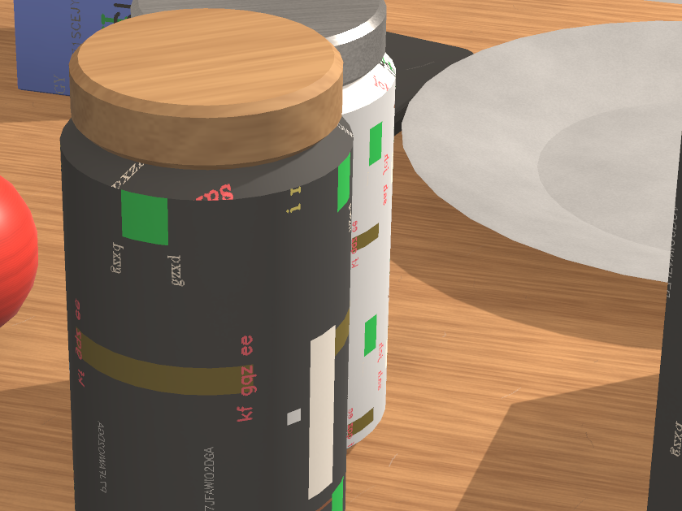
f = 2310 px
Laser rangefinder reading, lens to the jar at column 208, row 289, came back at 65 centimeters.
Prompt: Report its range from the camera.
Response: 65 centimeters

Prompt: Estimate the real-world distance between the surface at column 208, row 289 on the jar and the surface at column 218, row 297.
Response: 0.4 centimeters

